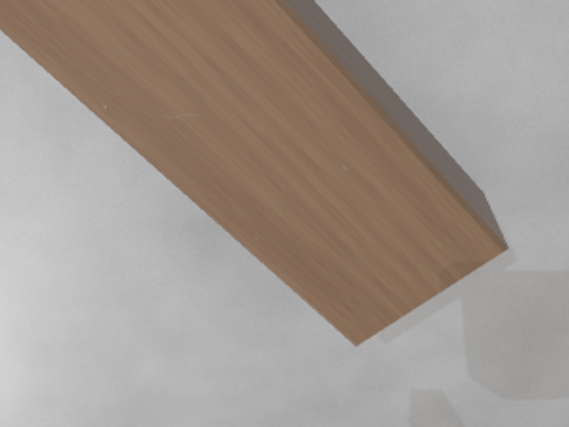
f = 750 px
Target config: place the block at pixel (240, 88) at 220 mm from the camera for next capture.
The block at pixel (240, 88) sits 174 mm from the camera.
